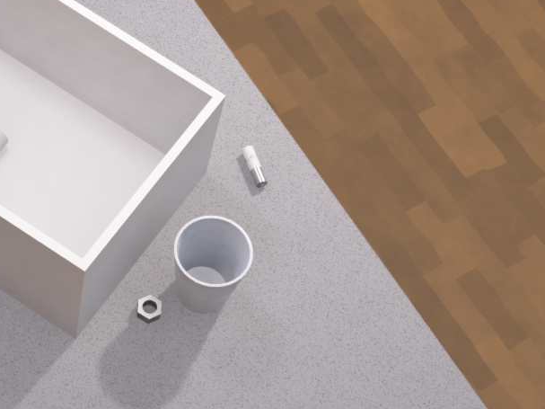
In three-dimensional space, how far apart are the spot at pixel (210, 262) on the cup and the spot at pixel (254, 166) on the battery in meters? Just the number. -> 0.14
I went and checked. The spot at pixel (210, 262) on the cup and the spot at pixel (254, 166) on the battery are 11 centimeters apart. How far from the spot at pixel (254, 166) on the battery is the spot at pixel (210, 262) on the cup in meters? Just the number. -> 0.11
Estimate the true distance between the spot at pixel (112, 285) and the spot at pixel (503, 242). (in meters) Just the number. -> 1.07
